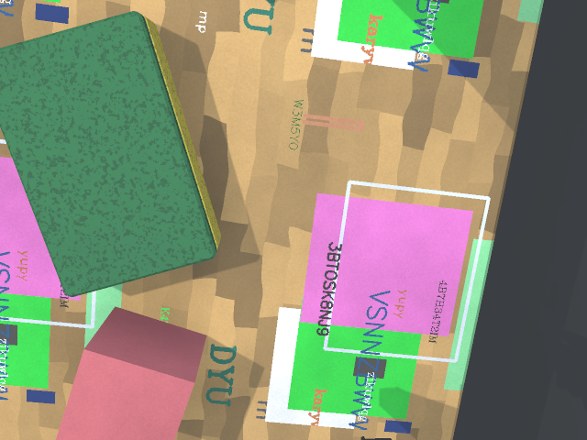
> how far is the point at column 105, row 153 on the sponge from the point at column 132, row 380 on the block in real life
83 millimetres
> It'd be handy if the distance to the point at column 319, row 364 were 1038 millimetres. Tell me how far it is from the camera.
247 millimetres
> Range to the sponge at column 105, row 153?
195 millimetres
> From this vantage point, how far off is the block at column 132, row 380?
200 millimetres
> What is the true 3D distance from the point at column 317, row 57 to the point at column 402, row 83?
36 millimetres
